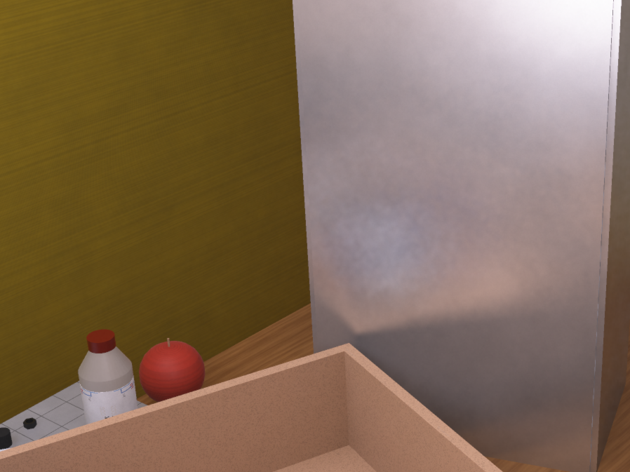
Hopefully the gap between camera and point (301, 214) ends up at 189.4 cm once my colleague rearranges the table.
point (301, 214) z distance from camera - 211.2 cm
